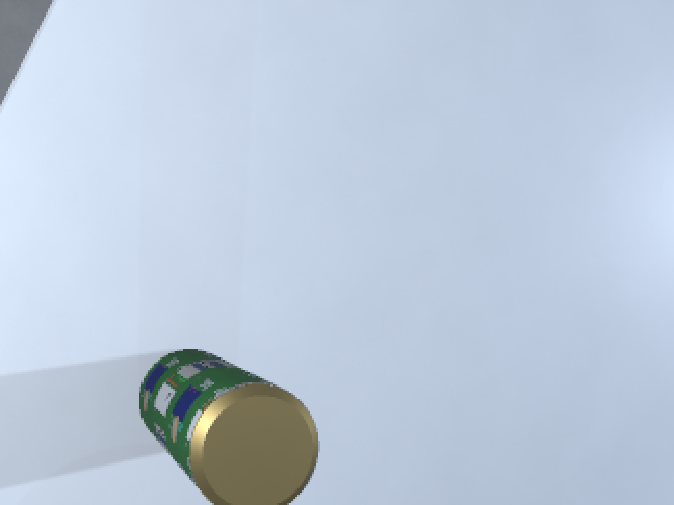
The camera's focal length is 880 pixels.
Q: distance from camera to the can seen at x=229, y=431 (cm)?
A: 33.2
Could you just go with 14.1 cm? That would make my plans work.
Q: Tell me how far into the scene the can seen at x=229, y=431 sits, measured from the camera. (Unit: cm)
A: 33.2
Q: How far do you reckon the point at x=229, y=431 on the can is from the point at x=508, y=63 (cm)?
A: 29.9
